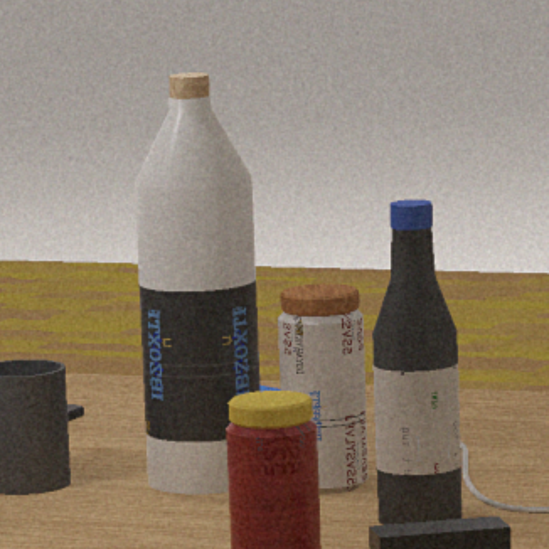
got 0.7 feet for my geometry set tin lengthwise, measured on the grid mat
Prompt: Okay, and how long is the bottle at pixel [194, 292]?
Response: 1 foot

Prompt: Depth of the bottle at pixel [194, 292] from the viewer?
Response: 9.2 feet

